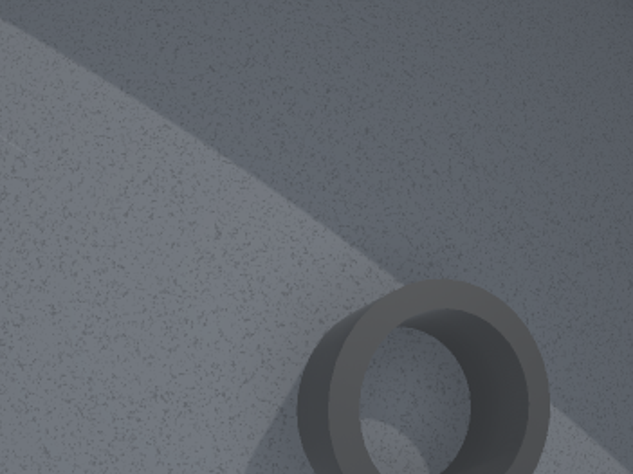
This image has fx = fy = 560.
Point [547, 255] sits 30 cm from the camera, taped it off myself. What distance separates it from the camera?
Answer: 30 cm
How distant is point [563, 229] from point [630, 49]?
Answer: roughly 19.8 cm
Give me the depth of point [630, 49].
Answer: roughly 38.7 cm
